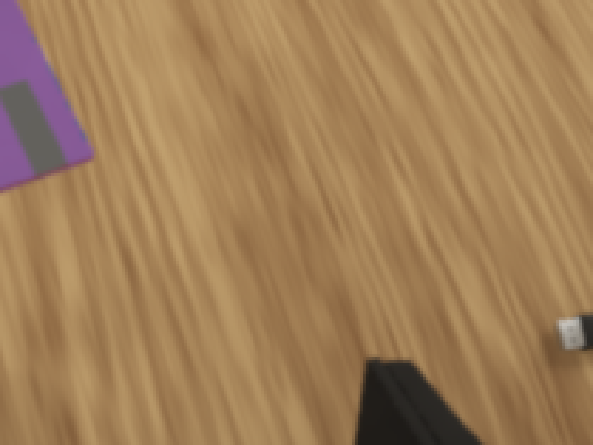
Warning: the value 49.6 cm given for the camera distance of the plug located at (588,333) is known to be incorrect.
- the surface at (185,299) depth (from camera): 29.6 cm
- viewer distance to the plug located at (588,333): 34.3 cm
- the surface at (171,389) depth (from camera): 28.1 cm
